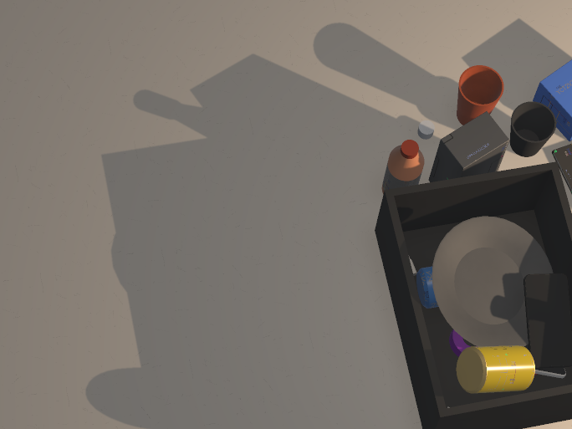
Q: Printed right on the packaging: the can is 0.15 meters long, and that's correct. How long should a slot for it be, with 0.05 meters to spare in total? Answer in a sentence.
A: That would be 0.2 meters.
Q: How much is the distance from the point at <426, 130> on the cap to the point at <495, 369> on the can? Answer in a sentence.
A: It comes to 0.66 meters.
